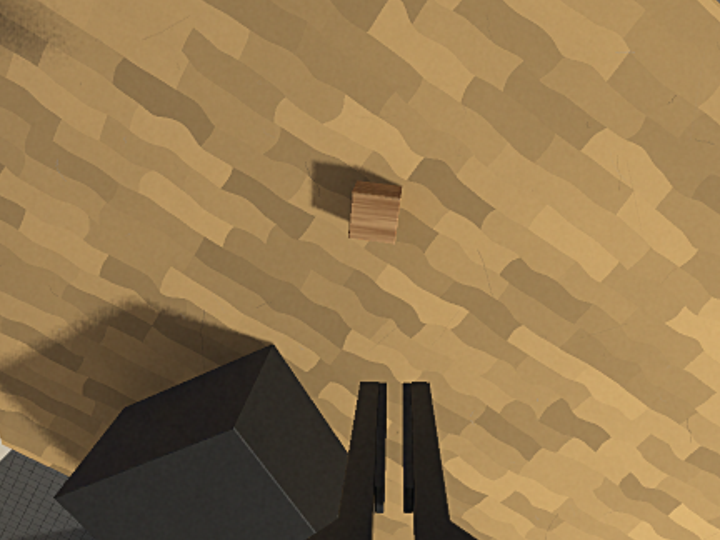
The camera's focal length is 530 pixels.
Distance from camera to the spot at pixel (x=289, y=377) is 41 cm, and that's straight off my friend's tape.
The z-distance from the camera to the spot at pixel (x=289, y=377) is 41 cm.
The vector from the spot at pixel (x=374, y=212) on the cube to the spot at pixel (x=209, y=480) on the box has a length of 20.2 cm.
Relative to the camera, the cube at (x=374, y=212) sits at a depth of 33 cm.
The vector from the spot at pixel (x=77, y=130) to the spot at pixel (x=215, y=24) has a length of 11.8 cm.
